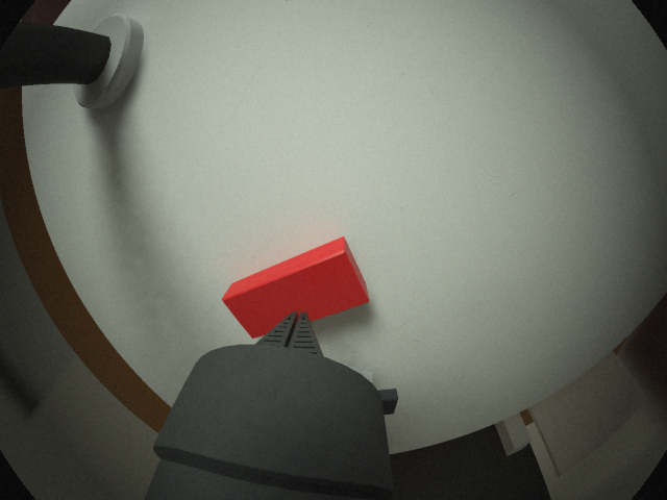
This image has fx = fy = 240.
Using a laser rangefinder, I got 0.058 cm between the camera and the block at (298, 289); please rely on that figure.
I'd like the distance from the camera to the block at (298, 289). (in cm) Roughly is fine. About 16 cm, going by the photo. Is 0.058 cm a typo?
